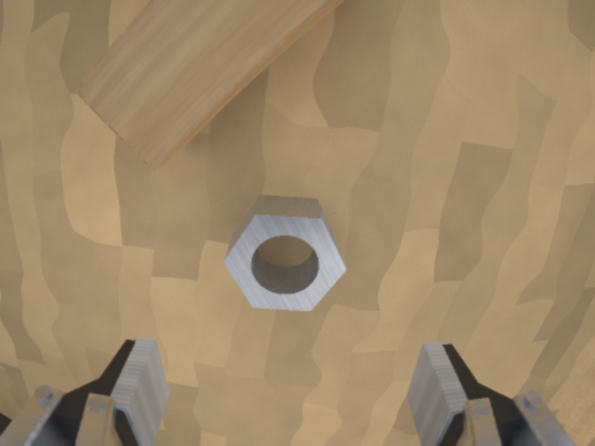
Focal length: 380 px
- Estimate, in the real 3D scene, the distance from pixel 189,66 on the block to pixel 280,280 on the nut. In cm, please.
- 8.8cm
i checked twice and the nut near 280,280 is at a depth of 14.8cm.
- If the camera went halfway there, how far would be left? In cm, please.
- 7.4cm
